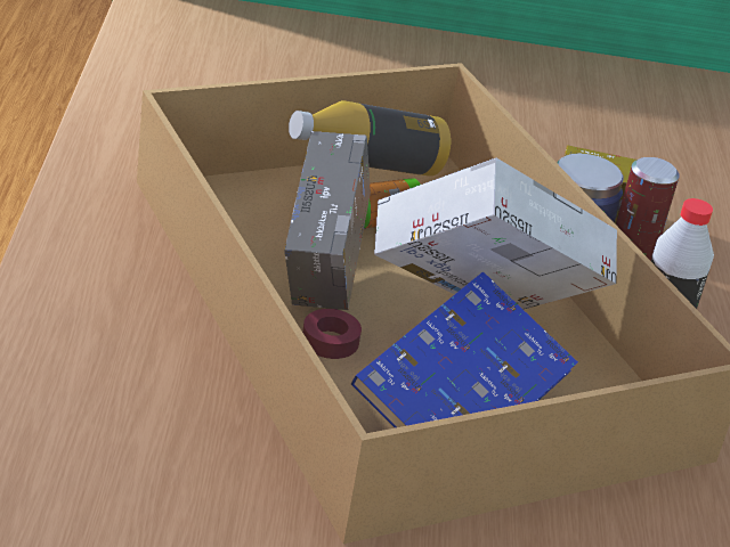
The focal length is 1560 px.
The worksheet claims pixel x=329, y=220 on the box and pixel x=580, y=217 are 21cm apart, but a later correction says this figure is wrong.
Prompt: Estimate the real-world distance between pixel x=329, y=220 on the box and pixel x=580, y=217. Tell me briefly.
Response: They're about 25cm apart.

